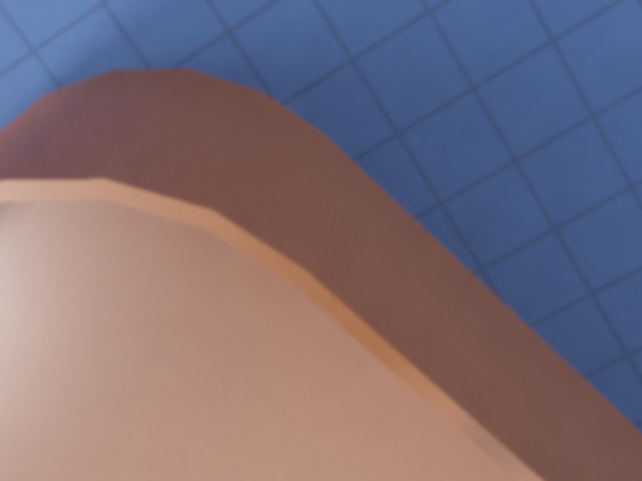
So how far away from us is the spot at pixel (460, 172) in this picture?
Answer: approximately 7.5 in
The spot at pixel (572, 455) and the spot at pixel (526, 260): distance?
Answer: approximately 1.9 in
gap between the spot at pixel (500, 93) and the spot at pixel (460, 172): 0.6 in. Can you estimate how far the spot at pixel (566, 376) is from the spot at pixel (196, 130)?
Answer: approximately 3.3 in
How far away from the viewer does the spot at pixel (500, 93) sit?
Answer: approximately 7 in
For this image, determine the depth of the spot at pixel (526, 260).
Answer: approximately 7.4 in
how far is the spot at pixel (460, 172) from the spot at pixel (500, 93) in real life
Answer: 0.6 in
